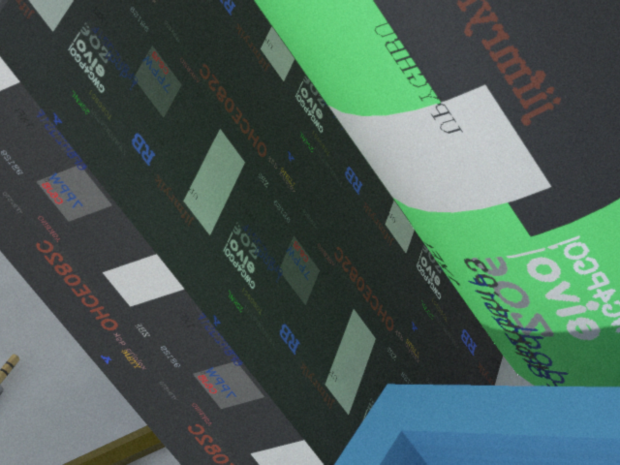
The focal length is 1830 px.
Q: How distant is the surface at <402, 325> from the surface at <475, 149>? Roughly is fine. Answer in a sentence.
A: The 3D distance between the surface at <475, 149> and the surface at <402, 325> comes to 0.11m.
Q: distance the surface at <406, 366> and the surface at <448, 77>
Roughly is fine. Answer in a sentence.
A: From the surface at <406, 366> to the surface at <448, 77> it is 0.12m.
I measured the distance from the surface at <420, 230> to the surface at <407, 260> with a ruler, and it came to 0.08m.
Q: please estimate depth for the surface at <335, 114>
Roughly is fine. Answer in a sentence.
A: Seen from the camera, the surface at <335, 114> lies at a depth of 0.4m.
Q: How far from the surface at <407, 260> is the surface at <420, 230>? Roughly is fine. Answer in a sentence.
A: As the crow flies, the surface at <420, 230> to the surface at <407, 260> is 0.08m.
